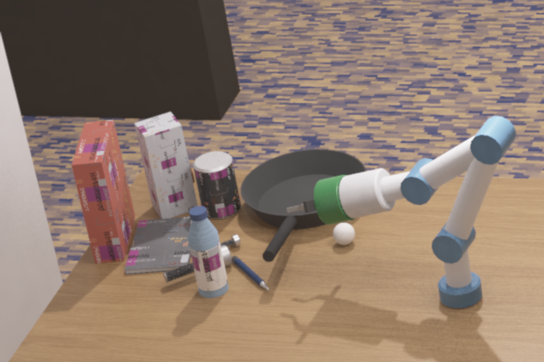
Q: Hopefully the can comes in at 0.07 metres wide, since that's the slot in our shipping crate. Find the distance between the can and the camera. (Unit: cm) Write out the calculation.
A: Real size ≈ 7.2 cm
Edges: (198, 189), (236, 181)
Size in the image = √((236 − 198)² + (189 − 181)²) = 39 px
Focal length ≈ 2070 px
Distance from the camera = focal length × real size ÷ size in the image = 2070 × 7.2 ÷ 39 = 382.2 cm
